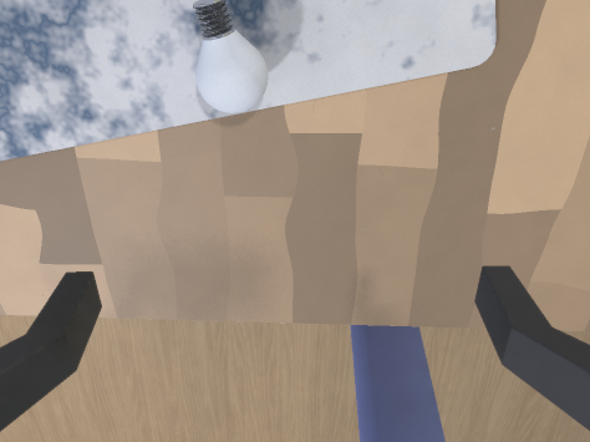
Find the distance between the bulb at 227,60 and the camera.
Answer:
0.222m
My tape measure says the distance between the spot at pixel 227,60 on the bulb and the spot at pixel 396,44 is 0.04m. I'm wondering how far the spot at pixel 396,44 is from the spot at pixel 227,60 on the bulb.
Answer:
0.04m
